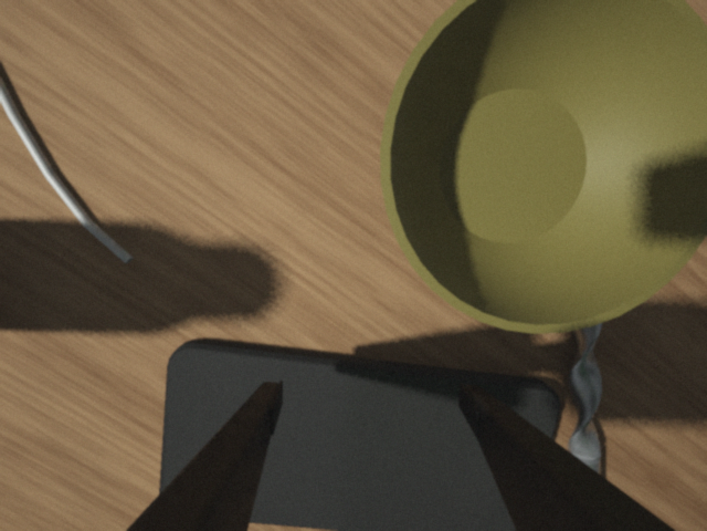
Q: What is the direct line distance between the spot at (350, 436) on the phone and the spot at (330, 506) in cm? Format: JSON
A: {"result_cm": 3.3}
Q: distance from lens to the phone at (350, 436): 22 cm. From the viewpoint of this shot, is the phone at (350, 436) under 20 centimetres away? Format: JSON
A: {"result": false}
